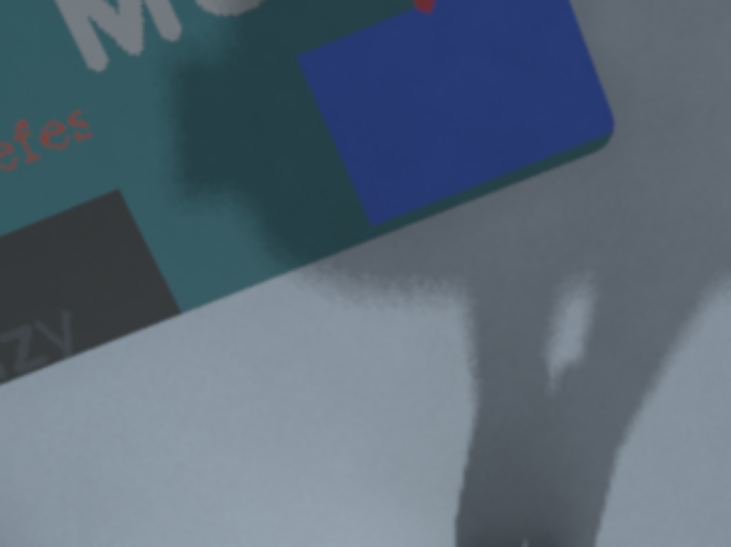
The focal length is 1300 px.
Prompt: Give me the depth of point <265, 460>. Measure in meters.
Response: It's roughly 0.156 metres from the lens.

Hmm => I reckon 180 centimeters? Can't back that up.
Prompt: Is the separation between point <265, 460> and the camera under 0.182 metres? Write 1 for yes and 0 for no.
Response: 1

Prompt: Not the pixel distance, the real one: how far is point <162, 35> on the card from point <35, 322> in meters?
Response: 0.036 metres or so.

